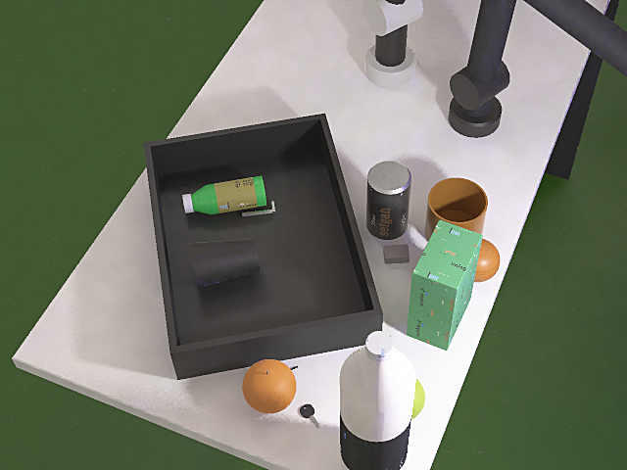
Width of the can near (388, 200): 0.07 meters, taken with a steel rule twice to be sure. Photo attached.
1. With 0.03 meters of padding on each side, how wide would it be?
0.13 meters
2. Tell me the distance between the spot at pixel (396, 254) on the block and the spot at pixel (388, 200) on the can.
about 0.11 meters
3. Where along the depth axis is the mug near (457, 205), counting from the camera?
about 1.71 meters
